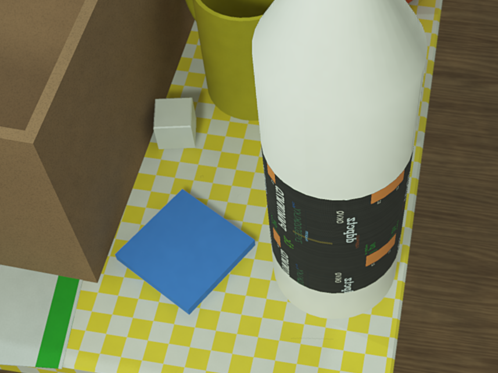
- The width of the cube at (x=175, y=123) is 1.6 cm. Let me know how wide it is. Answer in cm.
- 1.6 cm
